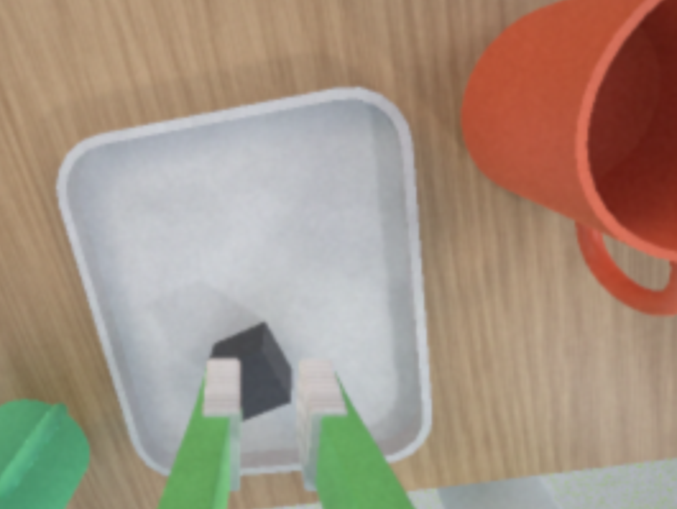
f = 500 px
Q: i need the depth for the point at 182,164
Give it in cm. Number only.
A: 25.4
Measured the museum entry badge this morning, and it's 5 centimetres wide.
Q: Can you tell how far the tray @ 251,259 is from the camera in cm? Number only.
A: 27.4
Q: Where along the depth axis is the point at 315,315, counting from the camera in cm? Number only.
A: 28.8
